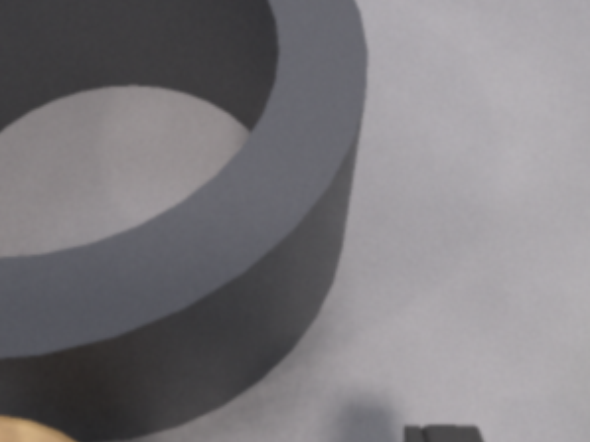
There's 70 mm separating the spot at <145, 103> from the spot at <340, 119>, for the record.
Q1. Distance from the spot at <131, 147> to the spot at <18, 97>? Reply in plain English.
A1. The 3D distance between the spot at <18, 97> and the spot at <131, 147> comes to 25 mm.

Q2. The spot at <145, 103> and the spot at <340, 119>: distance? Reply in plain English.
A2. The vector from the spot at <145, 103> to the spot at <340, 119> has a length of 70 mm.

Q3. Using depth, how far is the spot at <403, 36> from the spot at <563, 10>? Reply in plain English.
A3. The direct distance between the spot at <403, 36> and the spot at <563, 10> works out to 41 mm.

